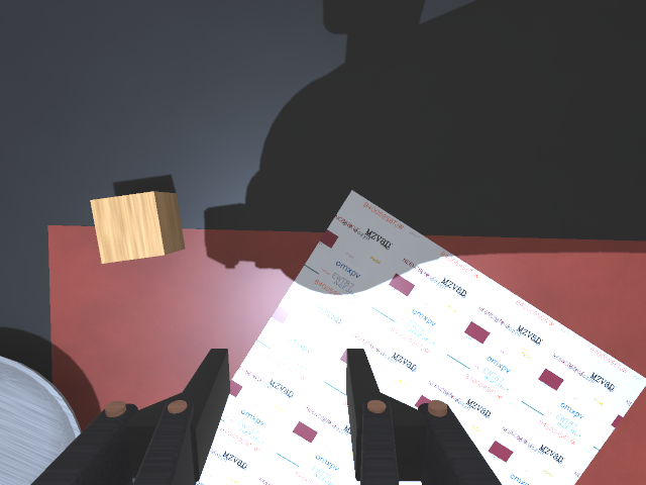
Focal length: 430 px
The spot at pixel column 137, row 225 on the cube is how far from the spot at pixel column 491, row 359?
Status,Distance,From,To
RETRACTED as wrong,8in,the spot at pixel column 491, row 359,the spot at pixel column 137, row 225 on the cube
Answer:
about 8.3in
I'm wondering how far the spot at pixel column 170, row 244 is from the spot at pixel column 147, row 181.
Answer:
about 1.8in
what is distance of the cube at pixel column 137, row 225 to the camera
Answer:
about 8.5in
